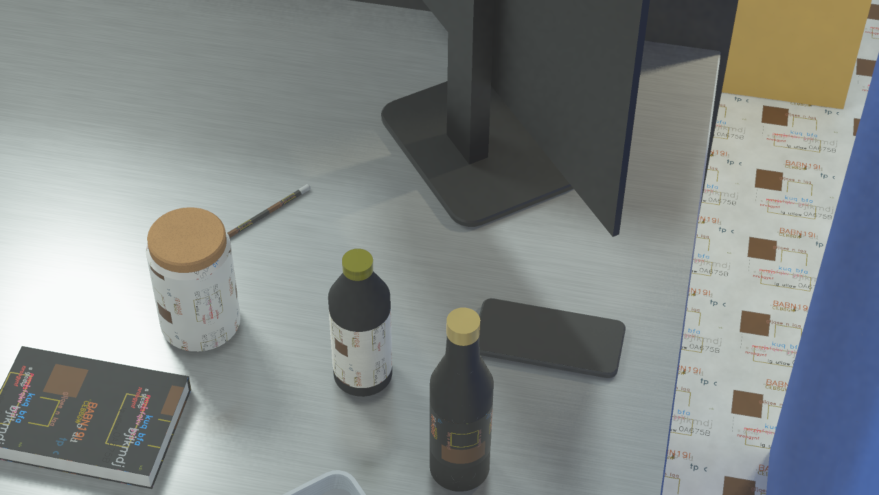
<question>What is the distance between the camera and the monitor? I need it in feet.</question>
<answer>around 5.6 feet</answer>
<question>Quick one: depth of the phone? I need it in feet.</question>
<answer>around 5.7 feet</answer>
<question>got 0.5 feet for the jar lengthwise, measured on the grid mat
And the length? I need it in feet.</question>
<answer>0.5 feet</answer>
